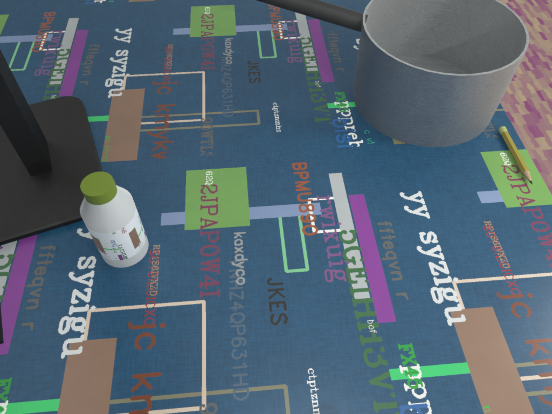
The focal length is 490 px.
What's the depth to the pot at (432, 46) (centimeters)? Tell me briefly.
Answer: About 72.9 cm.
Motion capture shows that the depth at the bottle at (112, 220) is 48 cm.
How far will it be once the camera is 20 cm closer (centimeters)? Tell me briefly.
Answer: That would be 28 cm.
